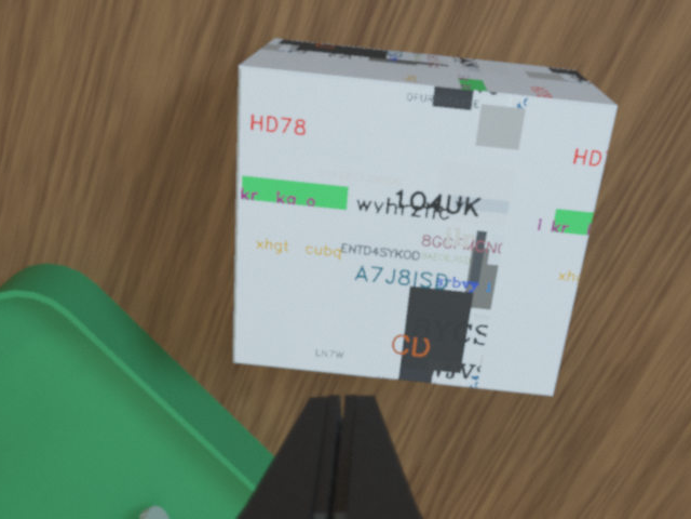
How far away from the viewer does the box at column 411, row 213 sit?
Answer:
19.7 centimeters
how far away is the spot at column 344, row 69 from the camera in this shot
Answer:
19.4 centimeters
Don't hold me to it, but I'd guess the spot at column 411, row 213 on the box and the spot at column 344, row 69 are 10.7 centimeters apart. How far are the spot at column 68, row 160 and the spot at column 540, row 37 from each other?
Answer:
15.9 centimeters
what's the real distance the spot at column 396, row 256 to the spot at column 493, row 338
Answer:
3.7 centimeters
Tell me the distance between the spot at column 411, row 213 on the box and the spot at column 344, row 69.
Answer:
4.1 centimeters
